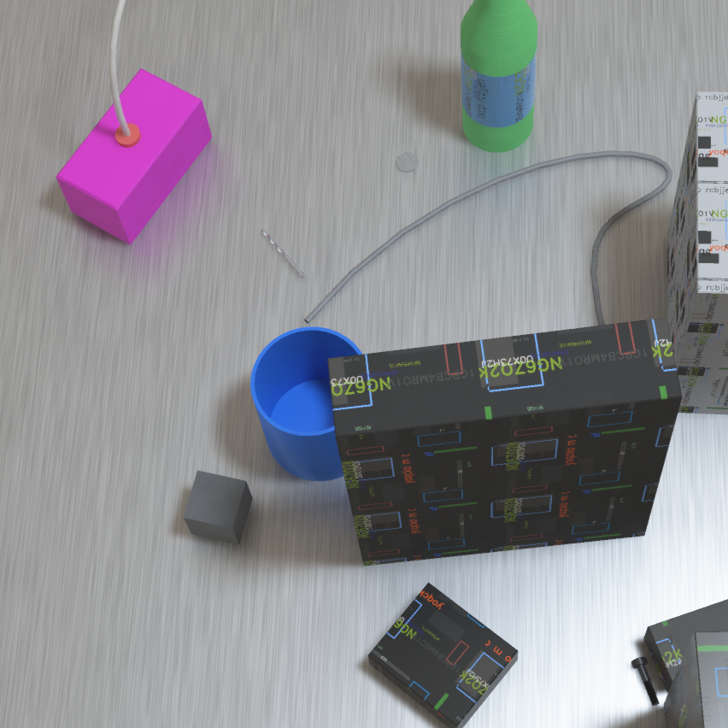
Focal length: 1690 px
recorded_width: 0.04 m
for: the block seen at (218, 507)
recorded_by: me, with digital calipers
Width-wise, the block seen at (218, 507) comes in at 0.04 m.
